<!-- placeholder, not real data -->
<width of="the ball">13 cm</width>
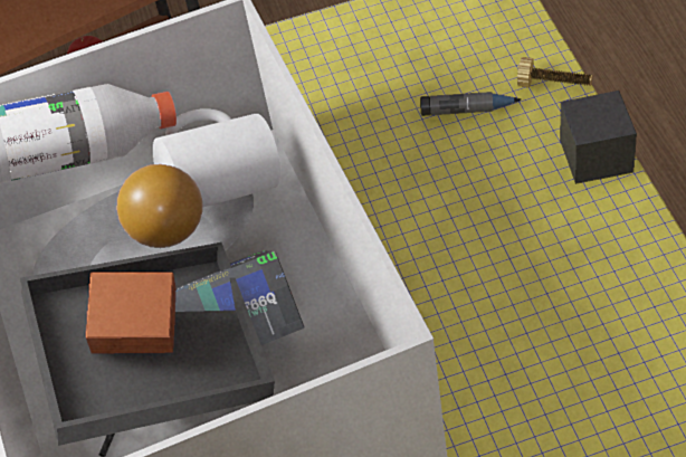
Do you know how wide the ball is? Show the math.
Depth: about 106.1 cm
Edges: (117, 206), (201, 206)
Size in pixels = 201 - 117 = 84 px
Focal length: about 1370 px
Real size = depth * size in pixels / focal length = 106.1 * 84 / 1370 = 6.5 cm
